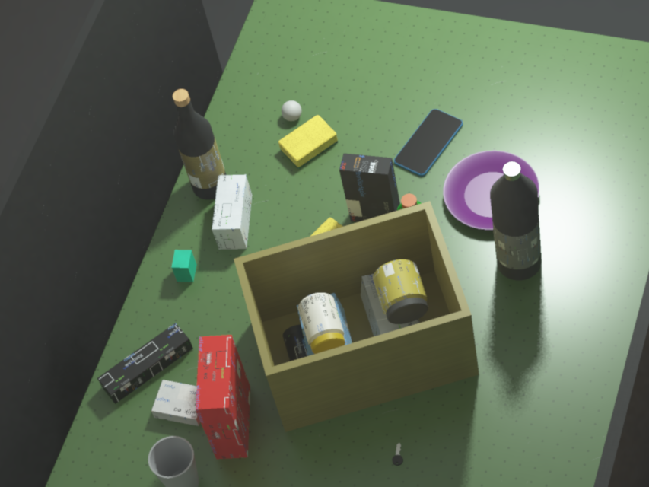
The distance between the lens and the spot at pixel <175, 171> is 408 cm.
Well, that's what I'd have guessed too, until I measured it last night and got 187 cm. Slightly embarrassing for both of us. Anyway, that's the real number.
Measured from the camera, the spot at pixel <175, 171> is 187 cm away.
